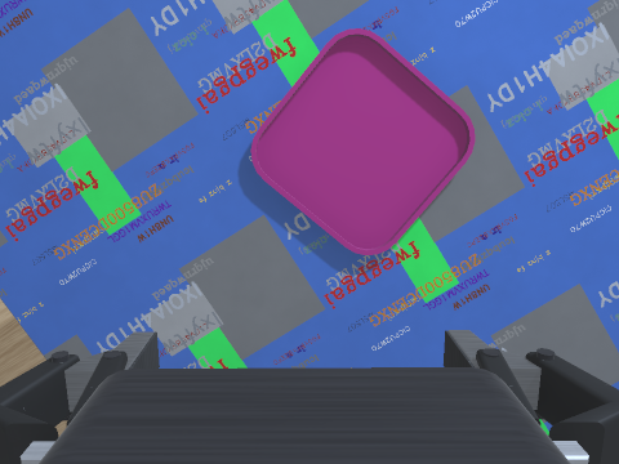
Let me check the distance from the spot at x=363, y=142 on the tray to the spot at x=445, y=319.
193 mm
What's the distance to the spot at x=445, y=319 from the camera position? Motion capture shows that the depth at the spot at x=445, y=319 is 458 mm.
458 mm
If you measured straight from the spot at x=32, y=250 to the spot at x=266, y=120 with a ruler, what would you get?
245 mm
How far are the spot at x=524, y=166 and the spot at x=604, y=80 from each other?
98 mm
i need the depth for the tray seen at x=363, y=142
428 mm
